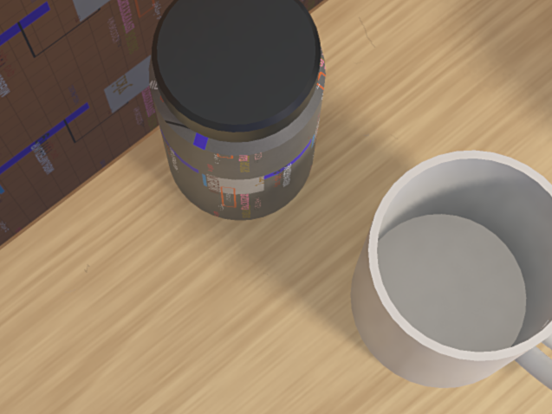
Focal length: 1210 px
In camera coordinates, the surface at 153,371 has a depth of 49.3 cm.
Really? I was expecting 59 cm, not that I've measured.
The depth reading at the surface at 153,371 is 49.3 cm.
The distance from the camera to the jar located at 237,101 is 40 cm.
